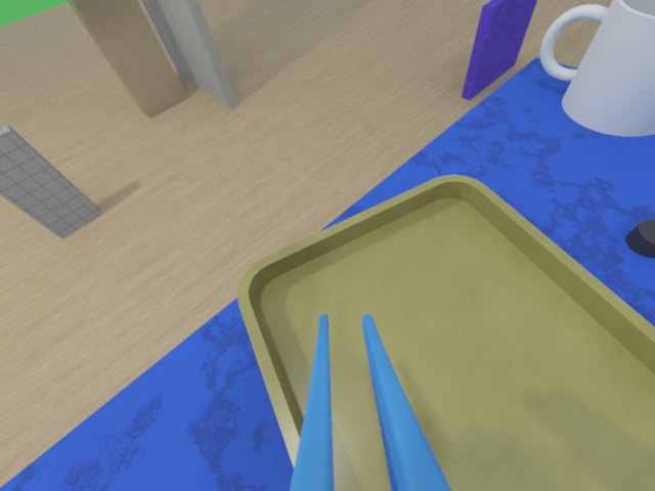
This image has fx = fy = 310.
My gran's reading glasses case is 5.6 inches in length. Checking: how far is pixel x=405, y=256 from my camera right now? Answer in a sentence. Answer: In camera coordinates, pixel x=405, y=256 has a depth of 8.8 inches.
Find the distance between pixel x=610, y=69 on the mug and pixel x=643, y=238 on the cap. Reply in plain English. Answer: Straight-line distance, pixel x=610, y=69 on the mug to pixel x=643, y=238 on the cap: 5.6 inches.
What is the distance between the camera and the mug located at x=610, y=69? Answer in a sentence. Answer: The mug located at x=610, y=69 sits 9.6 inches from the camera.
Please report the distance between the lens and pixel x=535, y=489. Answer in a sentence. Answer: The camera is separated from pixel x=535, y=489 by 5.7 inches.
